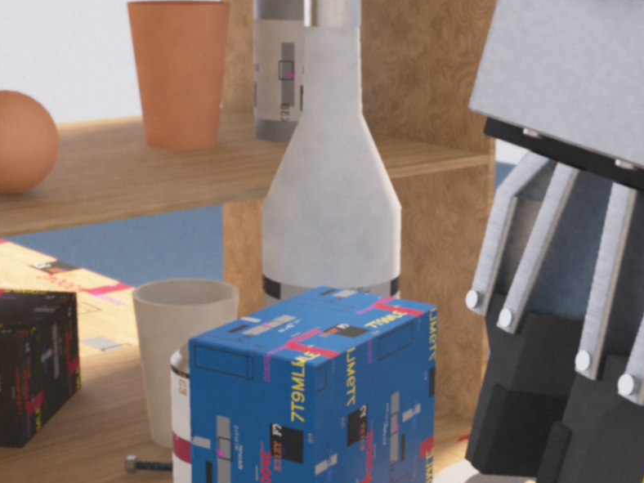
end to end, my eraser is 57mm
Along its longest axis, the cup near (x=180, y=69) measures 97mm.
